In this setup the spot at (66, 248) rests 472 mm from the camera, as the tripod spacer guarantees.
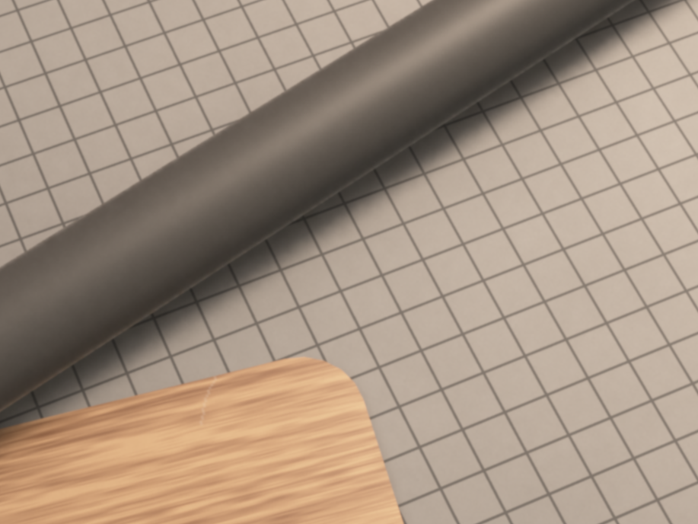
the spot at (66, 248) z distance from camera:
472 mm
